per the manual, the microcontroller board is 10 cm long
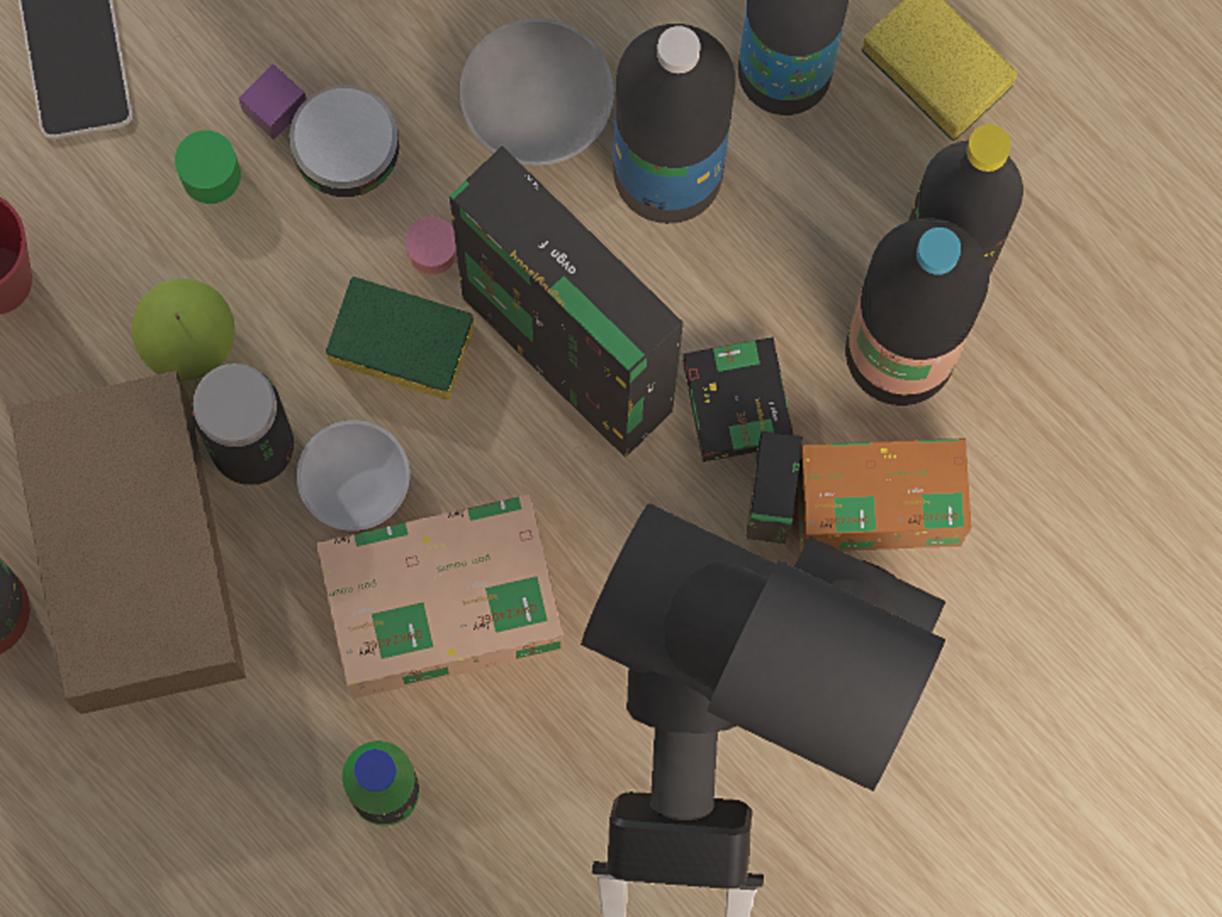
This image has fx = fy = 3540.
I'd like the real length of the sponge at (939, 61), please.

11 cm

